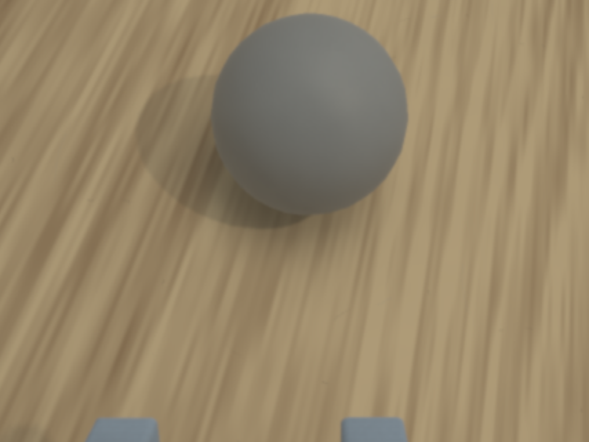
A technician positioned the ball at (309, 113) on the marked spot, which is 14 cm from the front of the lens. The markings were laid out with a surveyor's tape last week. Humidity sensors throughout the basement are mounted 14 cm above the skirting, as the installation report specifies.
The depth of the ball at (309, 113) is 14 cm.
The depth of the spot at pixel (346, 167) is 15 cm.
